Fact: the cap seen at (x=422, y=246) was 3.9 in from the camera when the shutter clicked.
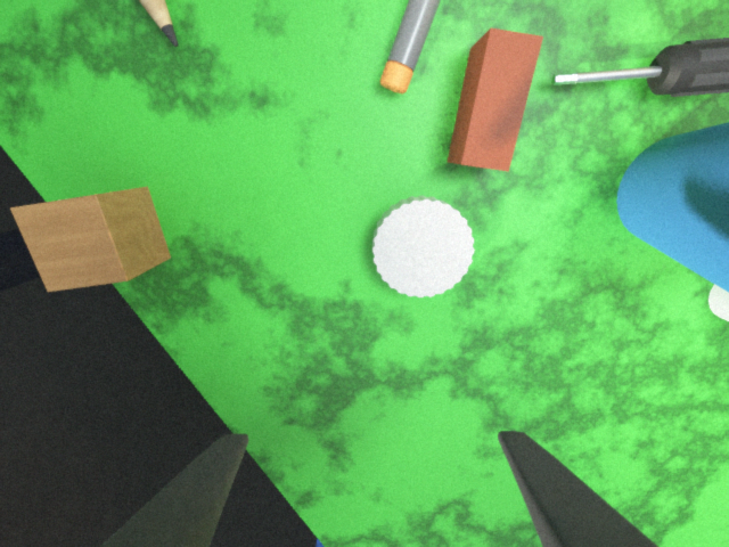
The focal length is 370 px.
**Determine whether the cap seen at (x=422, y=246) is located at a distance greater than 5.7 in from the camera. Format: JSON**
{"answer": false}

